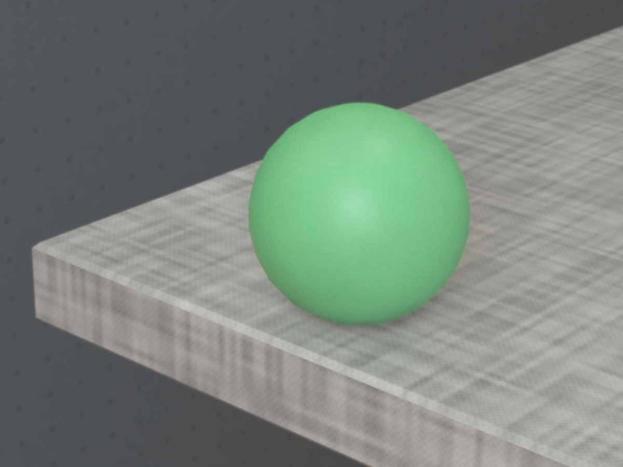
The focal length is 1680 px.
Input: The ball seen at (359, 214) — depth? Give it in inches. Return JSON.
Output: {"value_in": 18.6}
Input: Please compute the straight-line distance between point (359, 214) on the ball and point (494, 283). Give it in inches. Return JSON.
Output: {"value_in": 3.4}
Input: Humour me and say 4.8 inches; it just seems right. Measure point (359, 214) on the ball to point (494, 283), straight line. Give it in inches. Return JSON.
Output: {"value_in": 3.4}
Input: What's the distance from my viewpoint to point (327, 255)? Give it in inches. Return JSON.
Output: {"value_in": 18.7}
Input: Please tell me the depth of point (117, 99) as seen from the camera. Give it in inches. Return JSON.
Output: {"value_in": 38.1}
